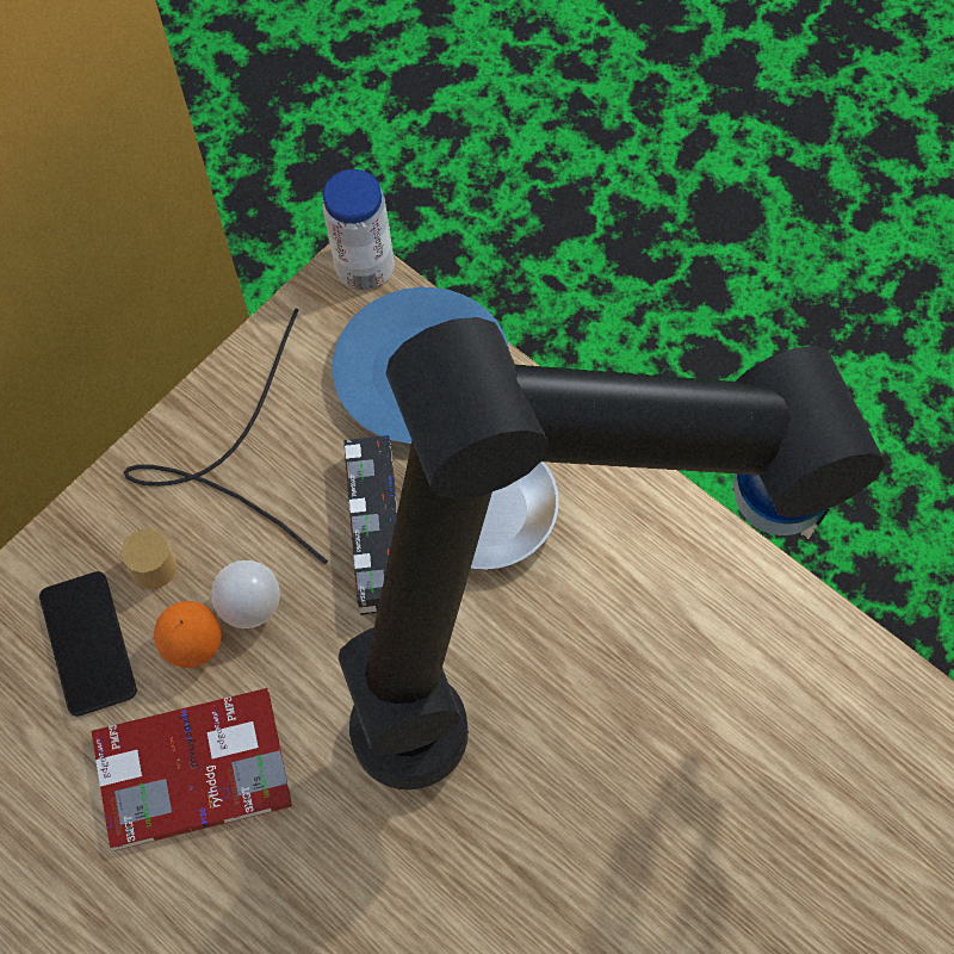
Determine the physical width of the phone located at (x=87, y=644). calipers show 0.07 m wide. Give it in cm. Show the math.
Real size = 7.0 cm (as stated)
There's nothing to calculate: the width is 7.0 cm.
